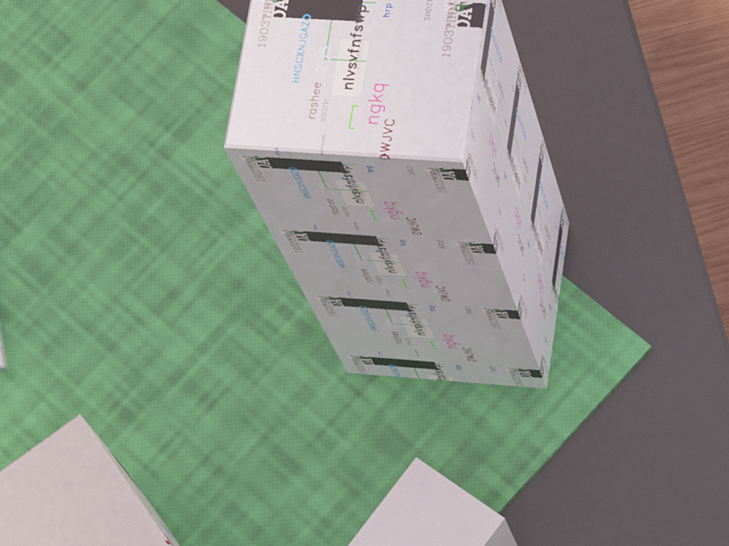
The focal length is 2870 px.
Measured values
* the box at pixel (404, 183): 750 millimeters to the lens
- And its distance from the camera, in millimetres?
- 750 millimeters
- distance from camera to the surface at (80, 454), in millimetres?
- 840 millimeters
